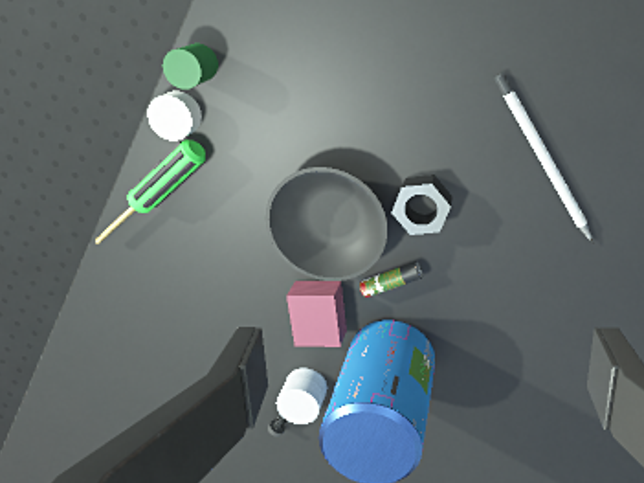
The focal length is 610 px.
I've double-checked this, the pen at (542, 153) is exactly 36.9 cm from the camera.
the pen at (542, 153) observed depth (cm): 36.9
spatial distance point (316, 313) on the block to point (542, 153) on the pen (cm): 19.6
